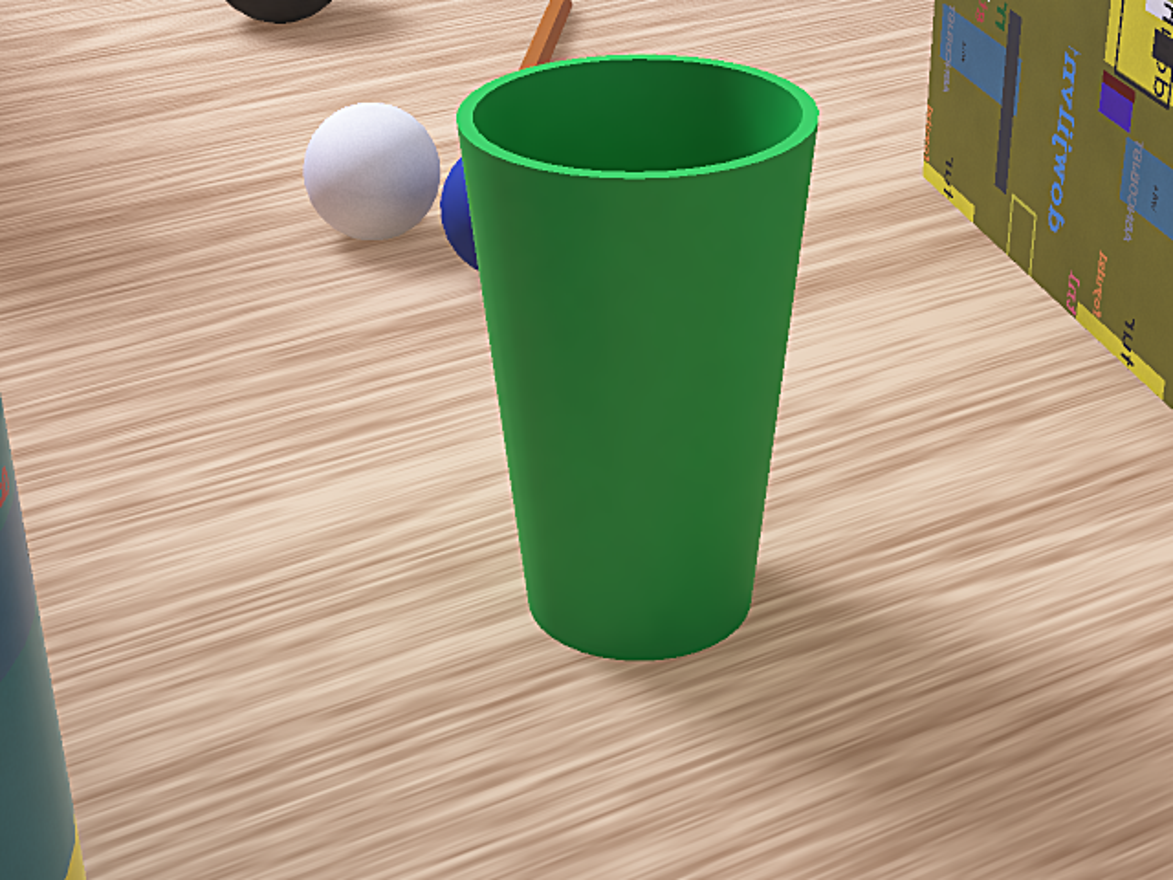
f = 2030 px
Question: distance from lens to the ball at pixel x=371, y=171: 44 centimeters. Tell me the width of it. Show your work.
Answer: Distance ≈ 44.0 cm (from the question)
Endpoints: (303, 171), (438, 171)
Apparent span = 438 − 303 = 135 px
Physical span = distance × apparent span / focal length = 44.0 × 135 / 2030 = 2.9 cm
